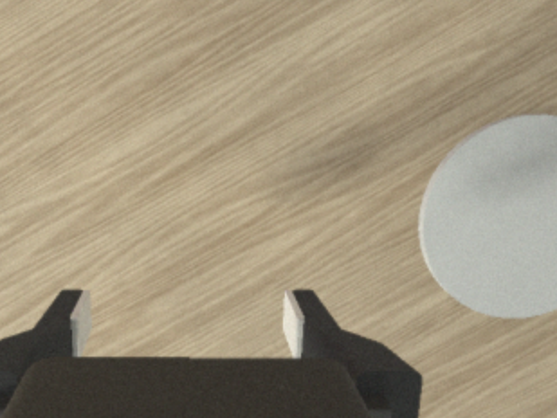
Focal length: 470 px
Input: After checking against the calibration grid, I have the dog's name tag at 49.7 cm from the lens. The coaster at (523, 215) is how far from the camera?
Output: about 23 cm
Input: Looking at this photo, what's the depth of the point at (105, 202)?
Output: about 19.2 cm
